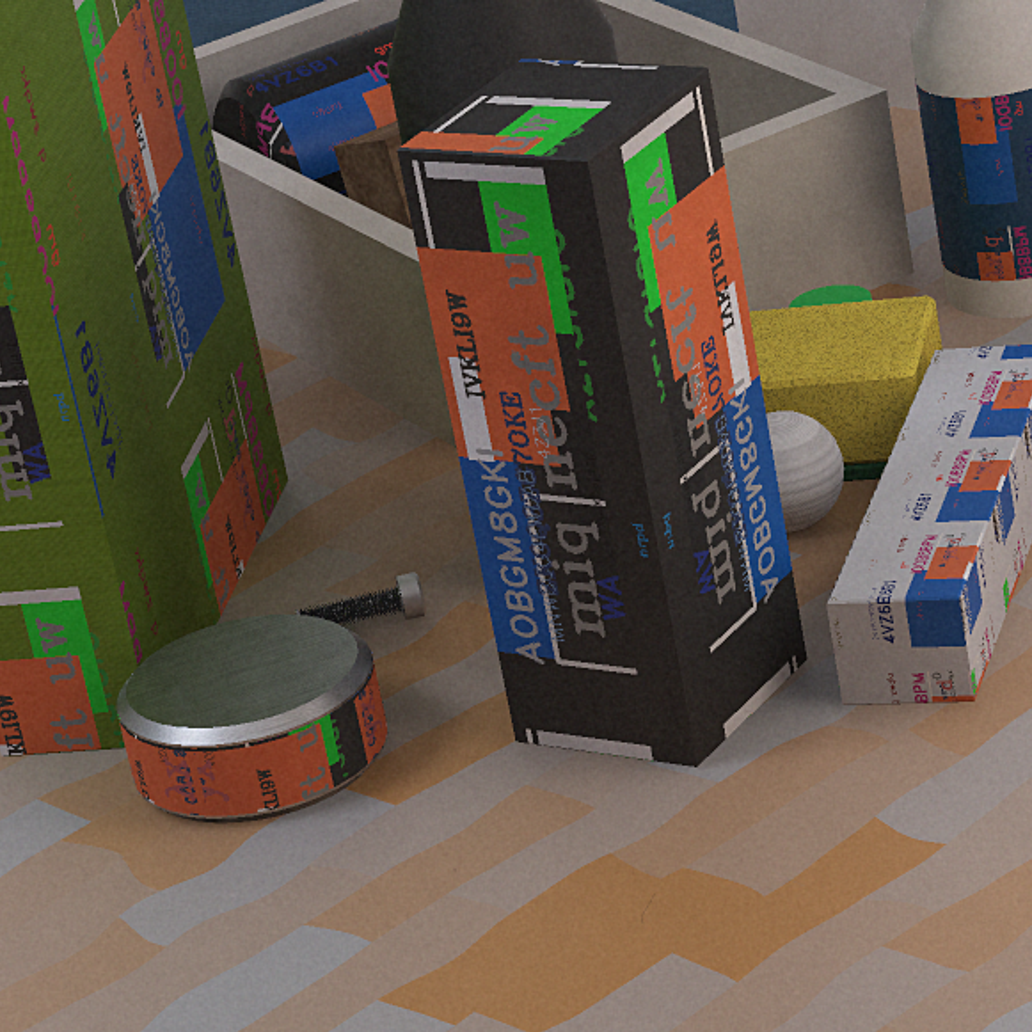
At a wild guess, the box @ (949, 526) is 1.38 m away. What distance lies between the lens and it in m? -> 1.52
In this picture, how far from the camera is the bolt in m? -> 1.62
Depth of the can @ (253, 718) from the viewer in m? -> 1.5
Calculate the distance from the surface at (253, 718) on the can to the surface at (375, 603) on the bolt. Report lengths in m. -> 0.13
